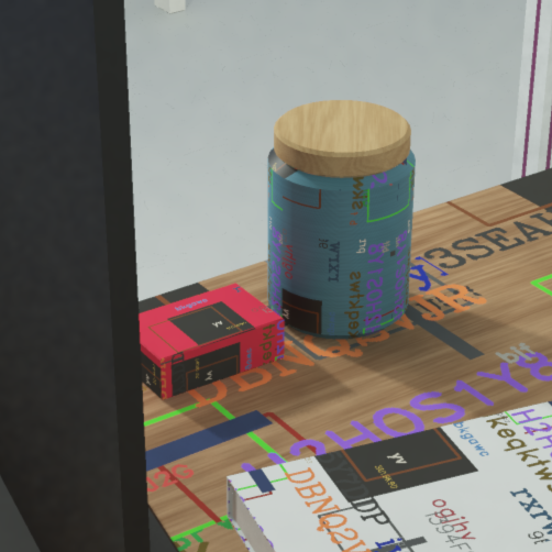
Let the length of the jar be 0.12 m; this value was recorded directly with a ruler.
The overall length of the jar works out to 0.12 m.
